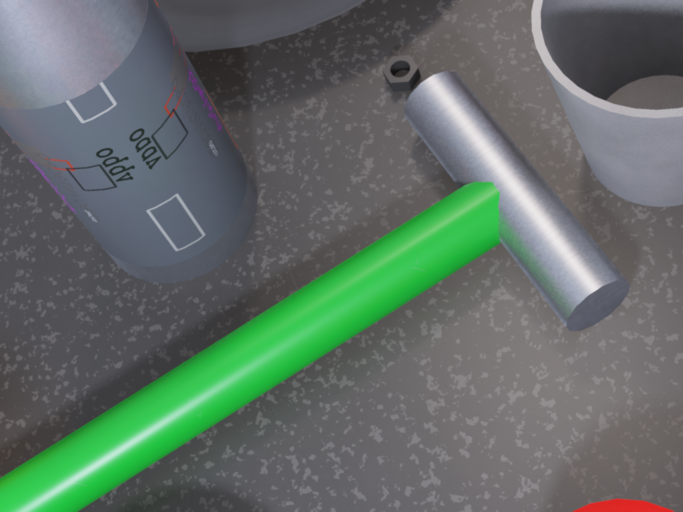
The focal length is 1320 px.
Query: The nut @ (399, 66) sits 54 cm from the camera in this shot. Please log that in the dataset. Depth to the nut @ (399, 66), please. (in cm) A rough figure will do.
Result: 54 cm from the camera.
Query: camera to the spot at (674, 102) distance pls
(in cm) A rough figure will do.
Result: 50 cm.
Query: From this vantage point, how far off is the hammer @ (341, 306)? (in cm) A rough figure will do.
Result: That's 47 cm.
